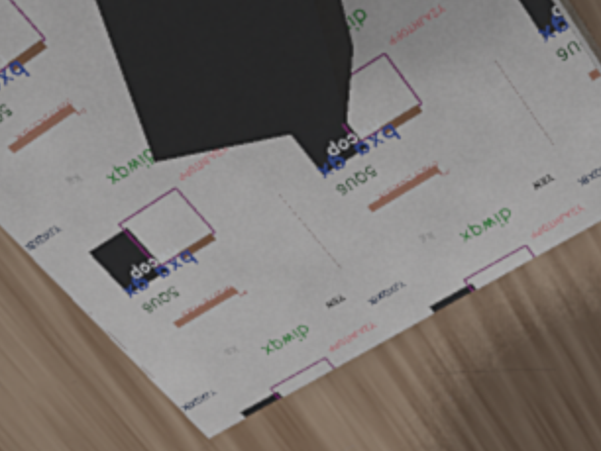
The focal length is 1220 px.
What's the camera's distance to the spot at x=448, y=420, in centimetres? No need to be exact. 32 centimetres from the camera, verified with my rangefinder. 32 centimetres.
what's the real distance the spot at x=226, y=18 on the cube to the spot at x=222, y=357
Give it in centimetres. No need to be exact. 11 centimetres.
